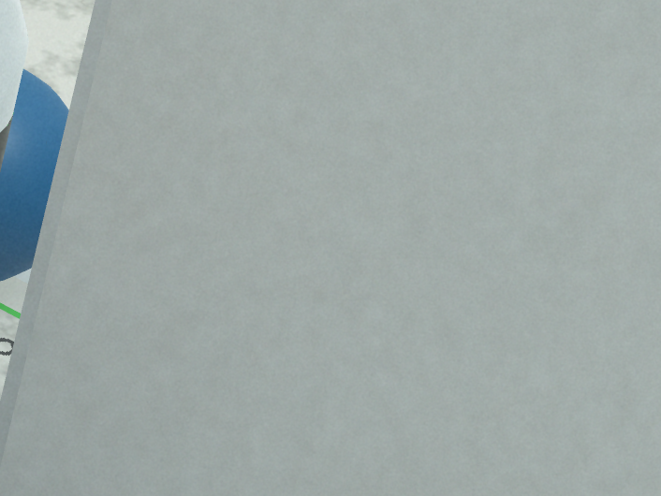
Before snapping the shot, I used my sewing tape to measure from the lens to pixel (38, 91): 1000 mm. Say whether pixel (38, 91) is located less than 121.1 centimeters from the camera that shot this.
yes
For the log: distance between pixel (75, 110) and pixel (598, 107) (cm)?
10.6 centimeters
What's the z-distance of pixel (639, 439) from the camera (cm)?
54.9 centimeters
